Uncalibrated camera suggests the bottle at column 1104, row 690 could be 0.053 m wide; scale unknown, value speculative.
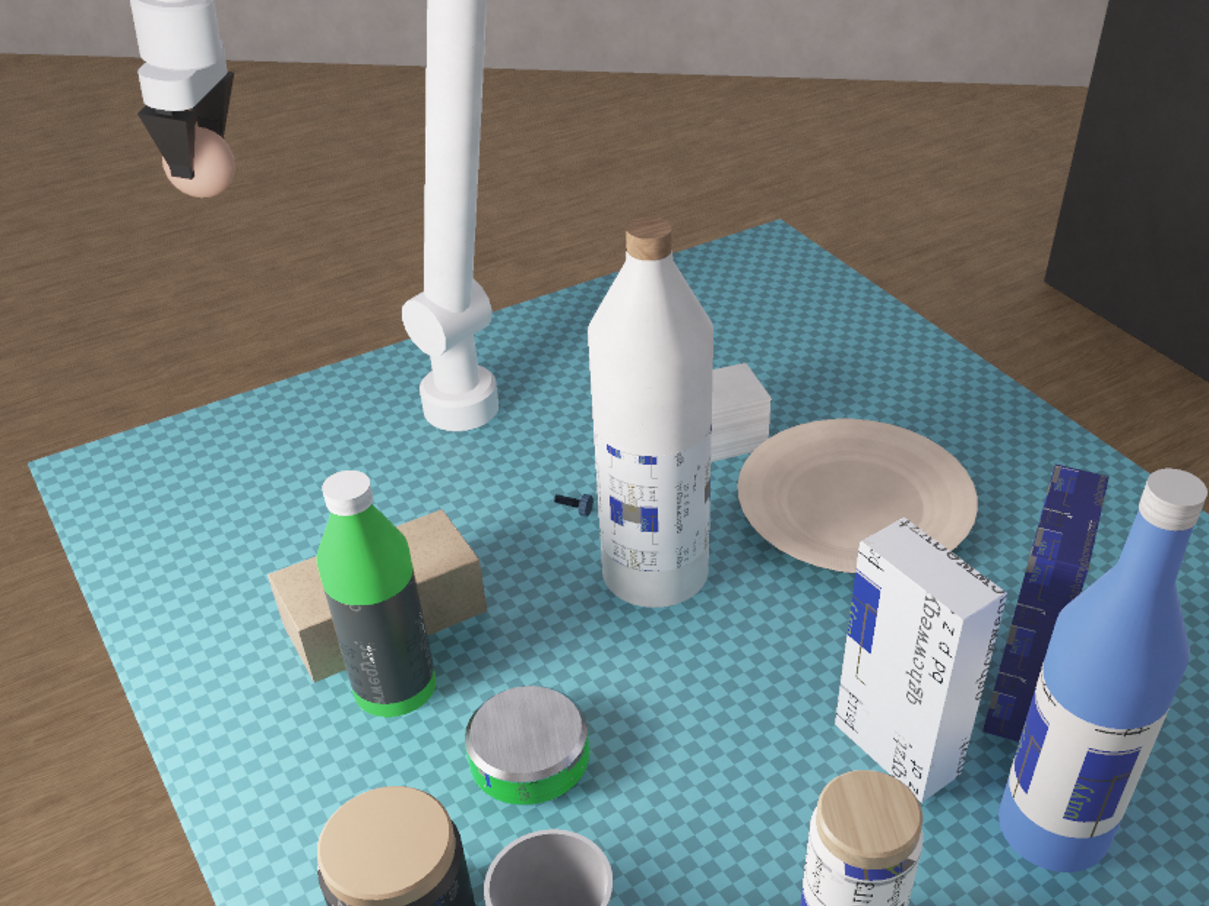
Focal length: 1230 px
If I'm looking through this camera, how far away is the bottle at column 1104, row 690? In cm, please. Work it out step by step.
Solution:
Actual span ≈ 7.3 cm
Opposite edges: (1050, 644), (1175, 694)
Span in pixels = √((1175 − 1050)² + (694 − 644)²) = 135 px
Distance from the camera = focal length × actual span ÷ span in pixels = 1230 × 7.3 ÷ 135 = 66.5 cm
